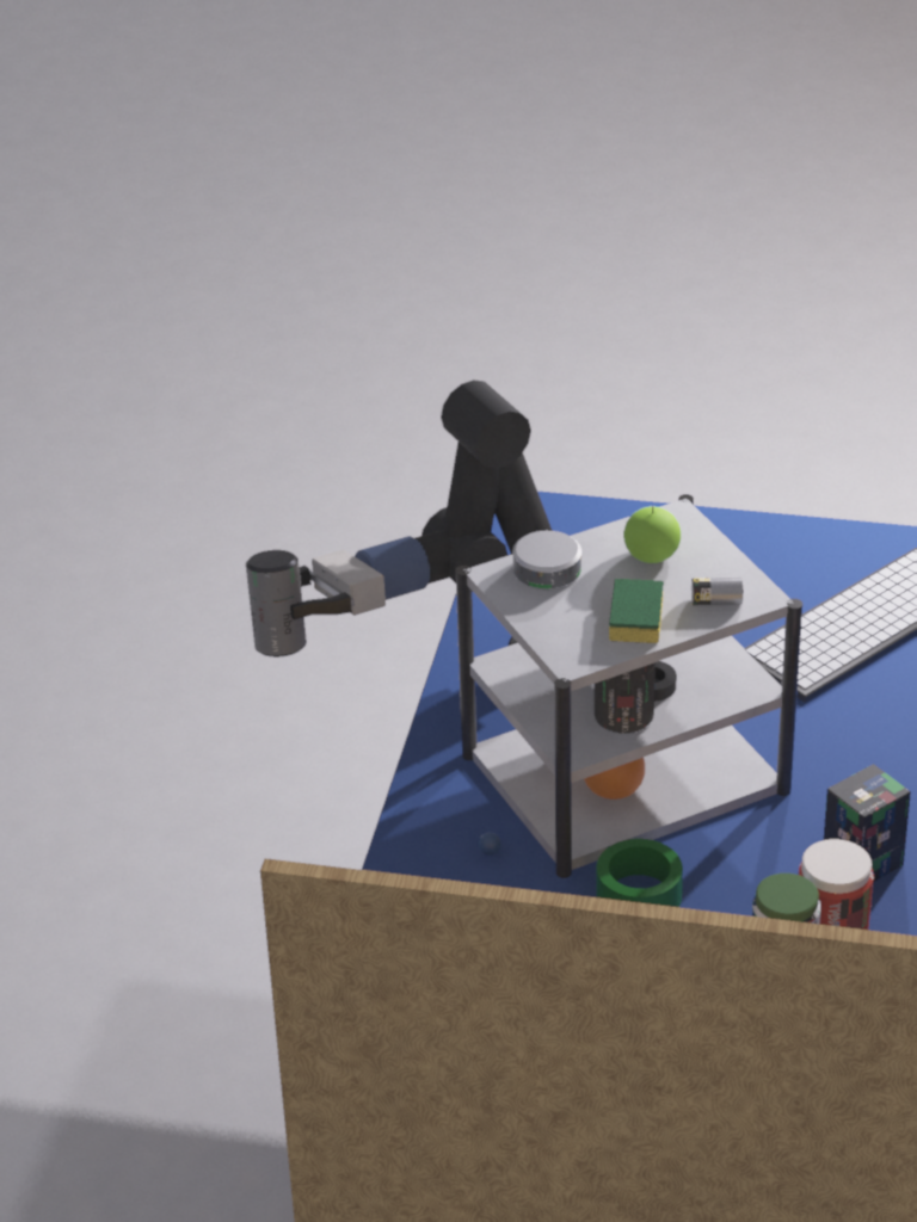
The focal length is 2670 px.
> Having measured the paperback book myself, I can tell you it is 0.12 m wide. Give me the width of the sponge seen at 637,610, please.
About 0.06 m
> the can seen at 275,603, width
About 0.06 m
